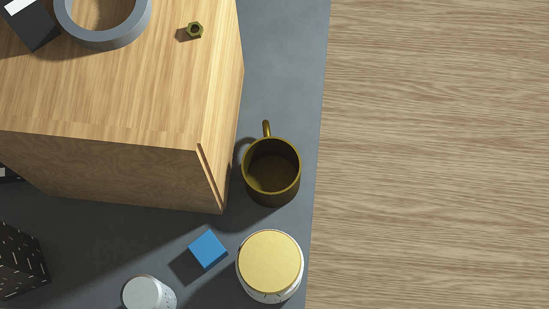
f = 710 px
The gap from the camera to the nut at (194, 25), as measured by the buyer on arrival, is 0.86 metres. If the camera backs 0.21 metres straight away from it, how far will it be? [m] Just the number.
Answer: 1.07
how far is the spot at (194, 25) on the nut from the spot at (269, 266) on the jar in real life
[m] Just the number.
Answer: 0.364
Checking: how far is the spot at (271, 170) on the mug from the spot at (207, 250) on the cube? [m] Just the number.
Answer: 0.177
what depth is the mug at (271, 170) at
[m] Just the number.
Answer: 1.196
